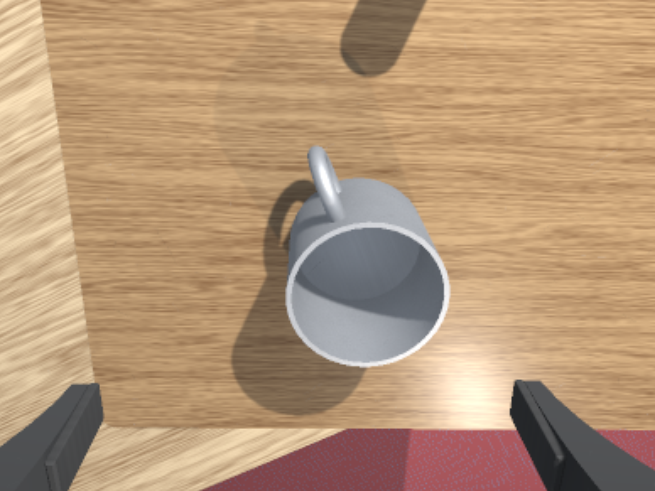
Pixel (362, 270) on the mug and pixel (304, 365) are 8.9 cm apart.
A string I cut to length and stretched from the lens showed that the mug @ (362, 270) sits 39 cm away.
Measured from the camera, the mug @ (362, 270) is 39 cm away.
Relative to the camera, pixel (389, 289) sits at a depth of 39.7 cm.
